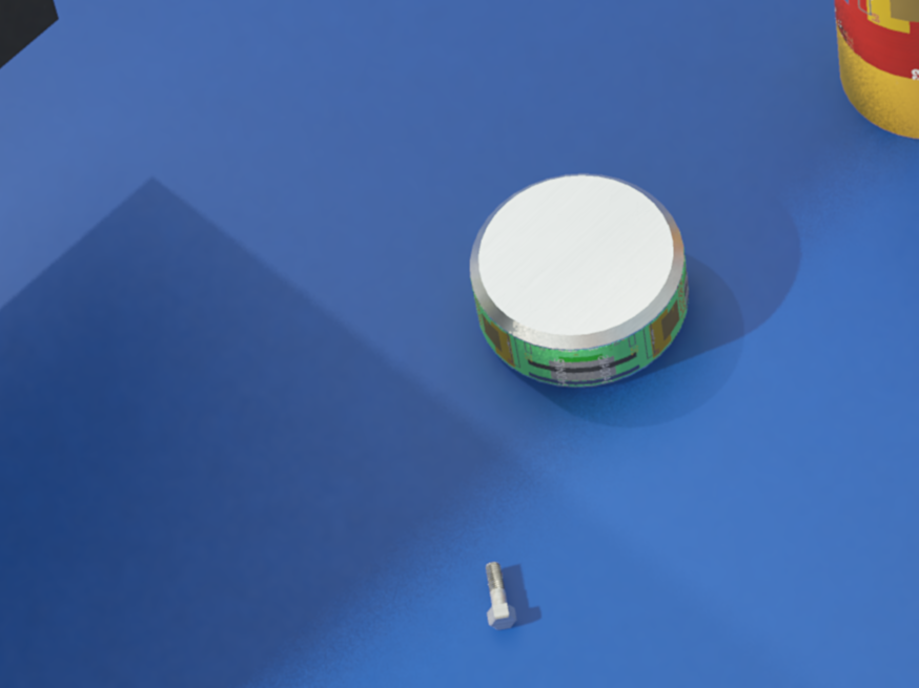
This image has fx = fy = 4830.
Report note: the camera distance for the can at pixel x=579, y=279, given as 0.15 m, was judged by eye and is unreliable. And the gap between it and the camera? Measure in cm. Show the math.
True span ≈ 8.4 cm
Endpoints: (474, 300), (684, 260)
Span in the image = √((684 − 474)² + (300 − 260)²) = 214 px
Distance from the camera = focal length × true span / span in the image = 4830 × 8.4 / 214 = 189.6 cm
